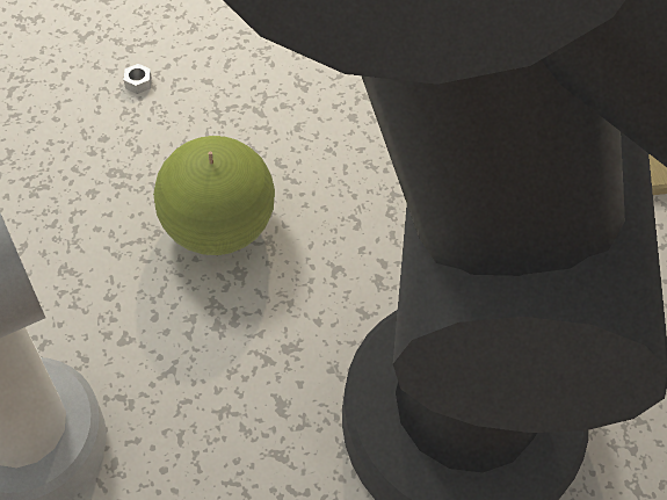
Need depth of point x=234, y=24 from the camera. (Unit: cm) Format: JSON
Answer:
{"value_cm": 75.1}
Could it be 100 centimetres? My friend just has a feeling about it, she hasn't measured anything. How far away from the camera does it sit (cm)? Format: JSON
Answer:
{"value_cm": 75.1}
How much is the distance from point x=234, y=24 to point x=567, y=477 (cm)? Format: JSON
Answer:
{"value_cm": 42.9}
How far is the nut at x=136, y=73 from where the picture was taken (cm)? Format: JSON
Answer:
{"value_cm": 71.4}
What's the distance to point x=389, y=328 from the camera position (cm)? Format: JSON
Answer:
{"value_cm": 57.8}
